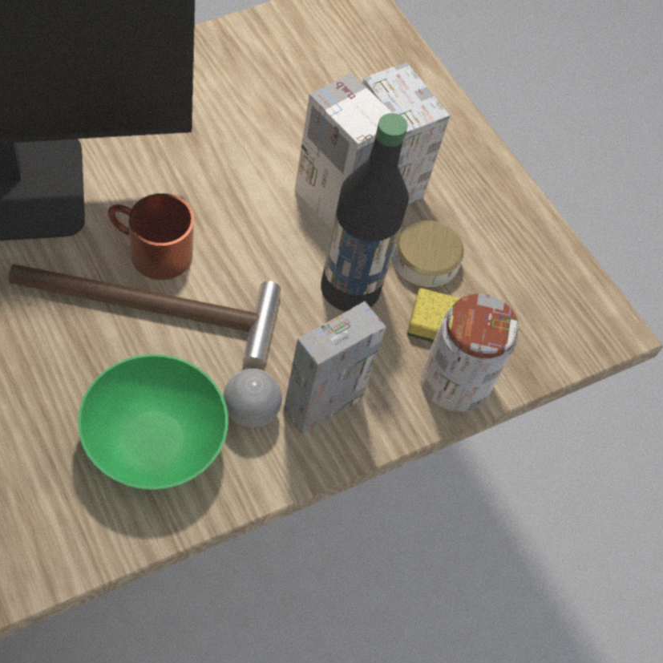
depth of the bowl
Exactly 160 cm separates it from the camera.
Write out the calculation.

Depth = 160.0 cm (your figure)
Answer: 160.0 cm
